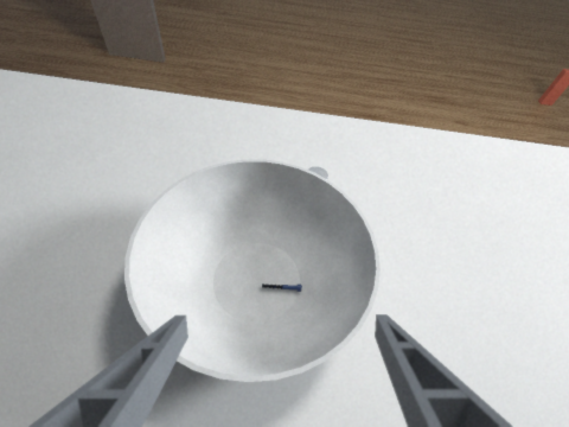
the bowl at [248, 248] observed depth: 298 millimeters
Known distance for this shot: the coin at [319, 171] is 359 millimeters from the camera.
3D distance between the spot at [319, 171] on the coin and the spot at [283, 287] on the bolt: 149 millimeters
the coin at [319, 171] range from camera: 359 millimeters
